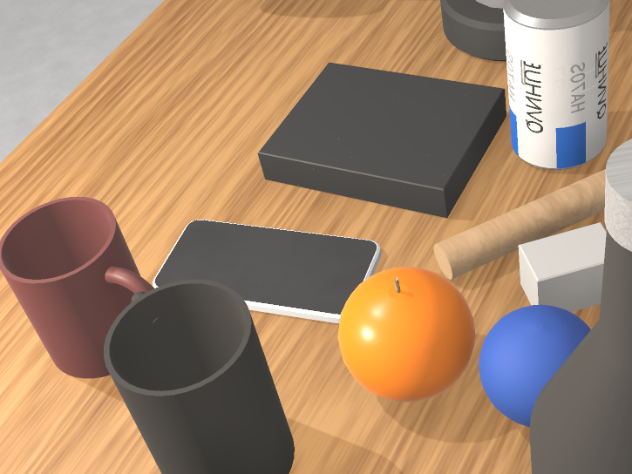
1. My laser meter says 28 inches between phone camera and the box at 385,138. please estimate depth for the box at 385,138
28 inches
